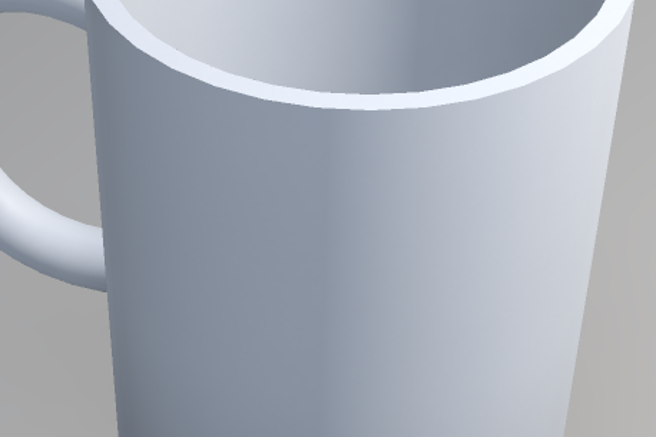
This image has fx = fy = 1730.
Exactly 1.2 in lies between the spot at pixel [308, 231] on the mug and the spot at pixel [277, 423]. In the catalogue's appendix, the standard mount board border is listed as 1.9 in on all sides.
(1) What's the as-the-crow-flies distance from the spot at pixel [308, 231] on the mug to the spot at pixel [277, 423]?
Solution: The answer is 1.2 in.
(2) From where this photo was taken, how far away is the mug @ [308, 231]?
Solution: Depth: 7.2 in.
